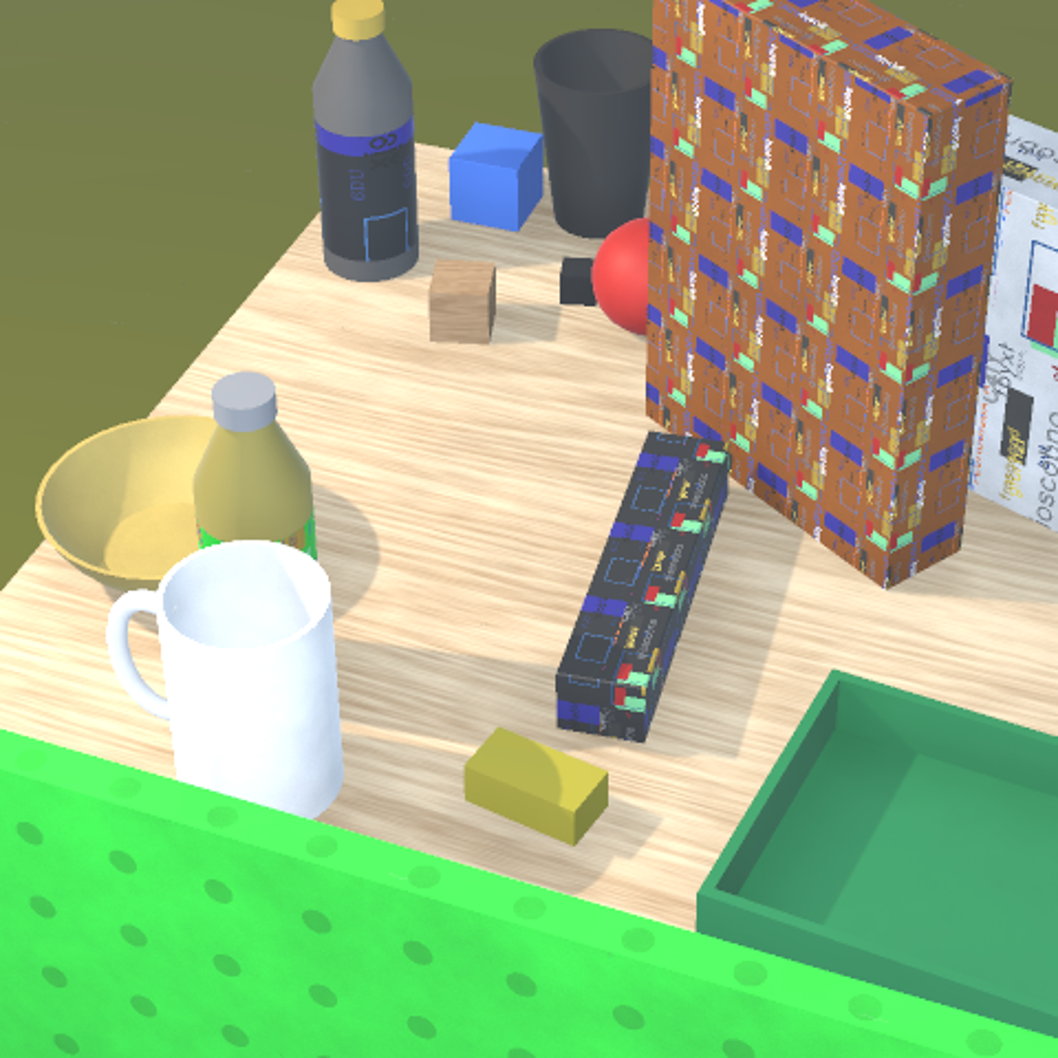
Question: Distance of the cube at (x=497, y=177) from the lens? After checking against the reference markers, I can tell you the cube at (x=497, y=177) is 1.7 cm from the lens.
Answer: Roughly 1.7 metres. The 1.7 cm figure must have the wrong number or unit.

